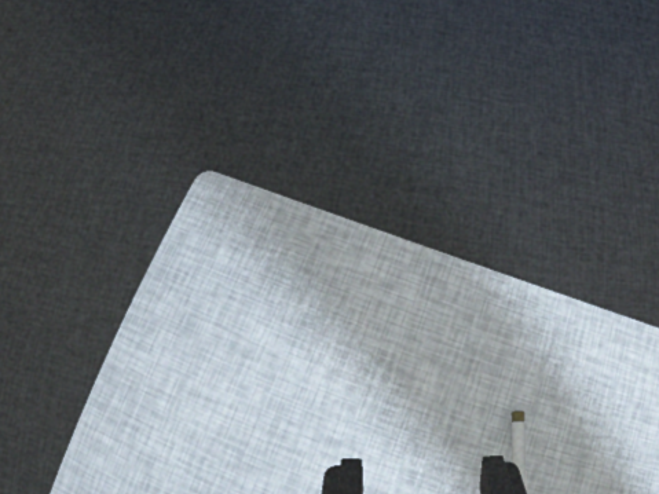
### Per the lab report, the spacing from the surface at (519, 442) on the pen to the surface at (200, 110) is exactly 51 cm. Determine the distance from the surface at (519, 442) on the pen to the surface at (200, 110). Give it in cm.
51 cm

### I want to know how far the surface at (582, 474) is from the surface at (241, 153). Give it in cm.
50.2 cm

